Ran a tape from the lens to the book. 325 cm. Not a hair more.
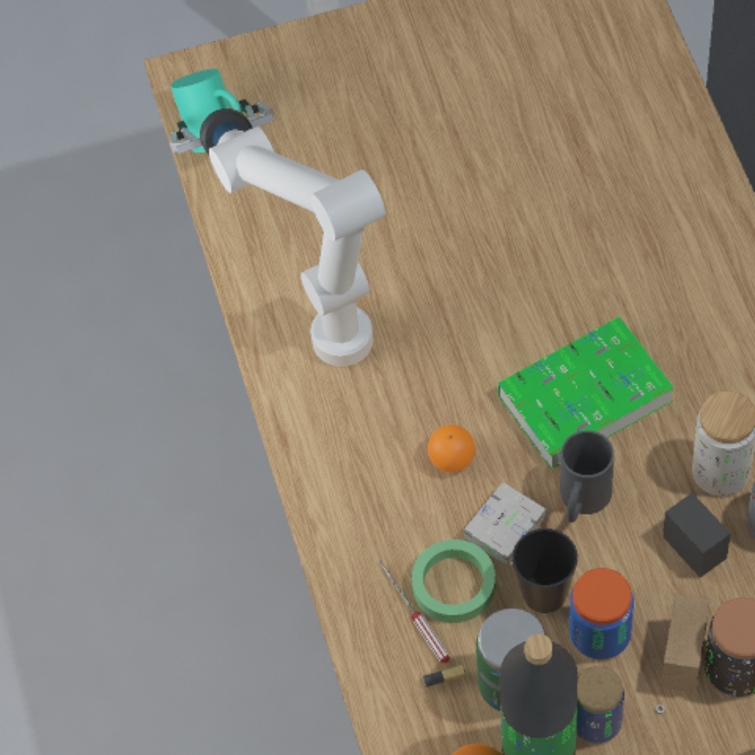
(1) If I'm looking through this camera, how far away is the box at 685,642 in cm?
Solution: 302 cm
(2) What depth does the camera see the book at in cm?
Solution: 325 cm
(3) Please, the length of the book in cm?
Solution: 20 cm
